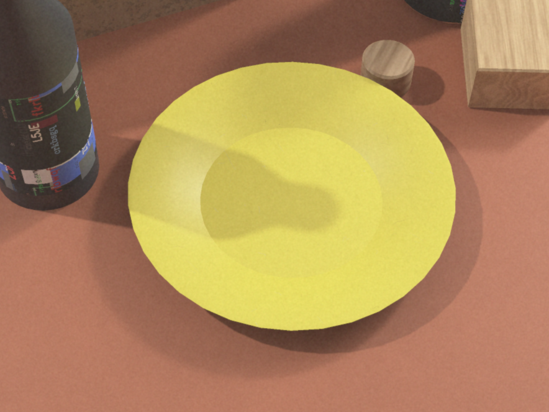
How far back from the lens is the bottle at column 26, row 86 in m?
0.566
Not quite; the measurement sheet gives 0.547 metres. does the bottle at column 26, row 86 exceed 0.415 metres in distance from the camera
Yes
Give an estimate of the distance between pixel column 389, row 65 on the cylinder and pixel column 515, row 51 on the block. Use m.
0.073
